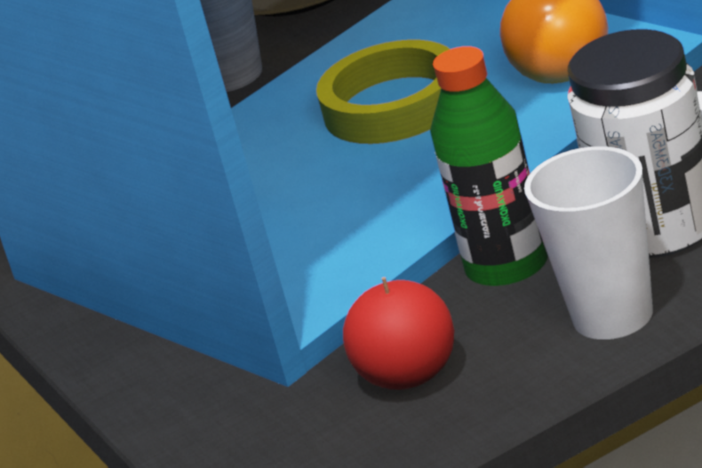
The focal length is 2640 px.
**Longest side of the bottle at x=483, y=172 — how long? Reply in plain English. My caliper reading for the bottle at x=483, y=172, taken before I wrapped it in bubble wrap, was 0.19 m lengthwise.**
0.19 m.

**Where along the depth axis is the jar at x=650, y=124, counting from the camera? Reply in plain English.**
1.94 m.

